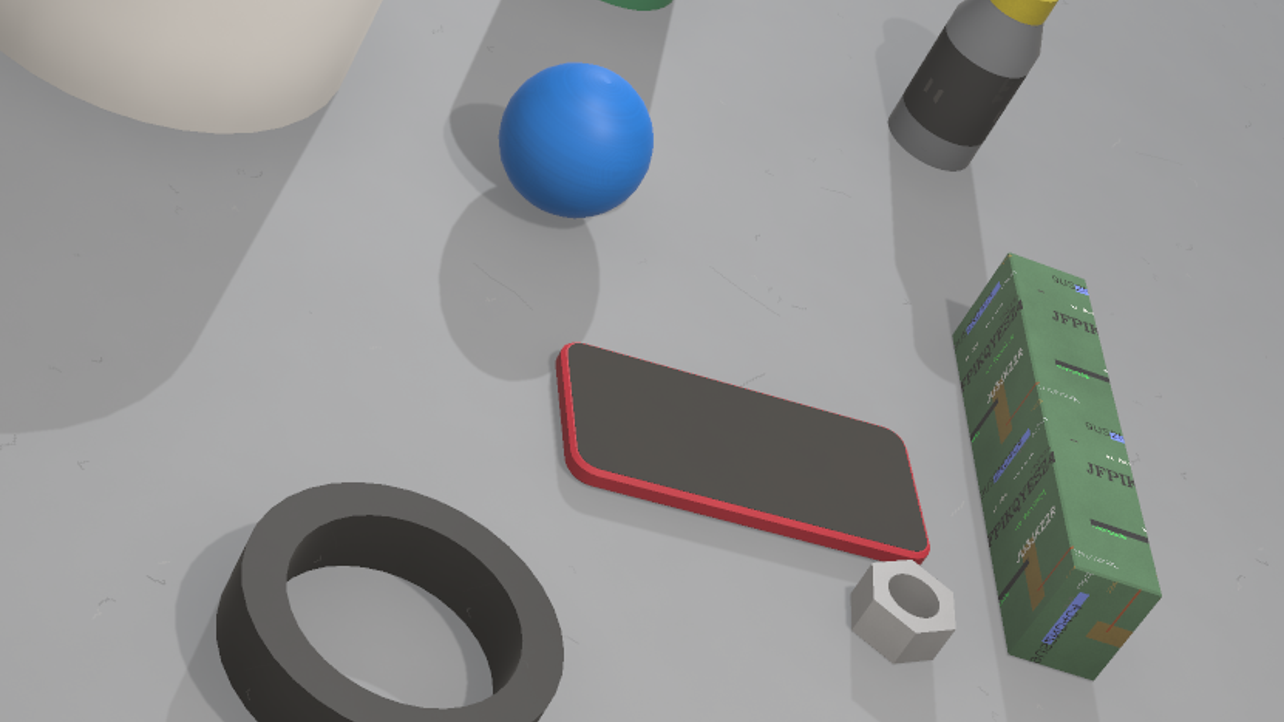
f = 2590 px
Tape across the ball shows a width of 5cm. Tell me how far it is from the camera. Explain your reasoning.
True size = 5.0 cm, as given
Edges: (499, 139), (652, 139)
Size in pixels = 652 − 499 = 153 px
Distance = focal length × true size / size in pixels = 2590 × 5.0 / 153 = 84.6 cm
